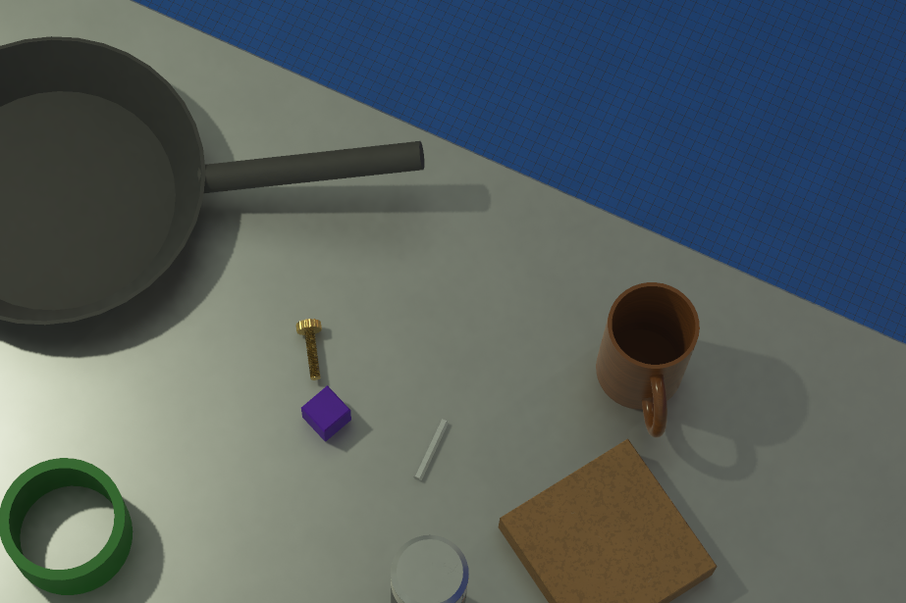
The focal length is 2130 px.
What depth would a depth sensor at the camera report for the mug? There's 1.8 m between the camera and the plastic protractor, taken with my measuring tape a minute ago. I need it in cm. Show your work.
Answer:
Actual size ≈ 6.4 cm
Edges: (602, 340), (685, 369)
Size in the image = √((685 - 602)² + (369 - 340)²) = 88 px
Depth = focal length × actual size / size in the image = 2130 × 6.4 / 88 = 154.9 cm
